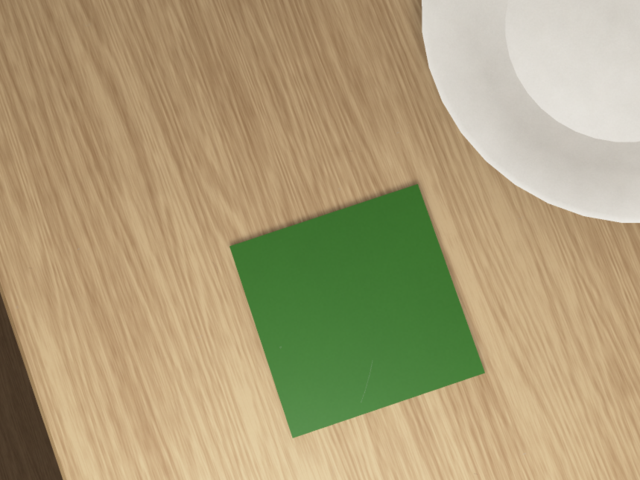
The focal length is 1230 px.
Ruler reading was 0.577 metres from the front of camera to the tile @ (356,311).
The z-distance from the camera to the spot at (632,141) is 0.589 metres.
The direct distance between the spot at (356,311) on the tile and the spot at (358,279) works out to 0.015 metres.
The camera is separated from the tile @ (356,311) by 0.577 metres.
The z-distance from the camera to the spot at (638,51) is 0.596 metres.
